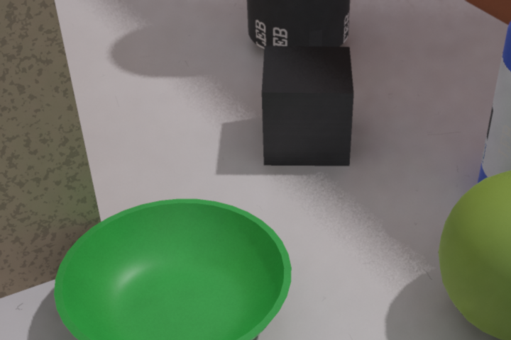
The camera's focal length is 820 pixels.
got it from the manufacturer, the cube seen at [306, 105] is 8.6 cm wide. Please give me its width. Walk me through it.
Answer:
Physical size ≈ 8.6 cm (from the question)
So the width is 8.6 cm.
